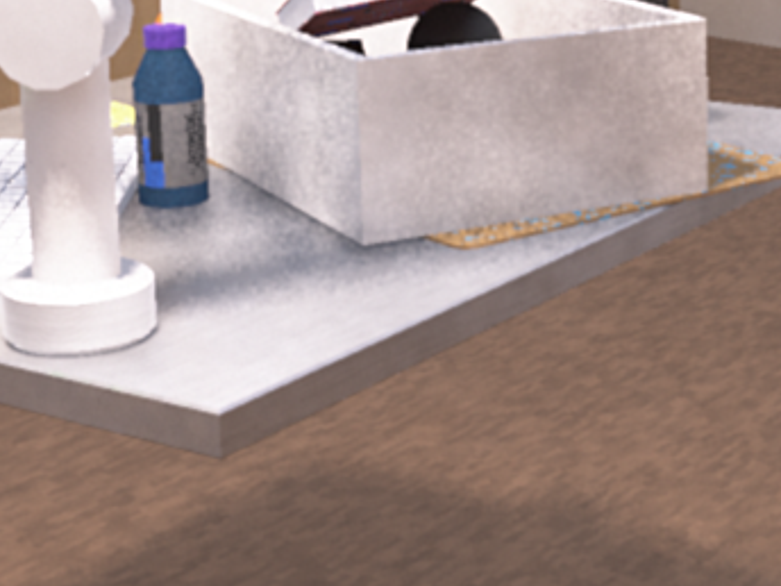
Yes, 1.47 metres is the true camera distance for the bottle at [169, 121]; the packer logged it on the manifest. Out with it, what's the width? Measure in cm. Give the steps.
Depth = 147.0 cm (as stated)
Opposite edges: (133, 117), (206, 113)
Size in the image = √((206 - 133)² + (117 - 113)²) = 73 px
Focal length ≈ 2130 px
Actual size = depth · size in the image / focal length = 147.0 · 73 / 2130 = 5.0 cm
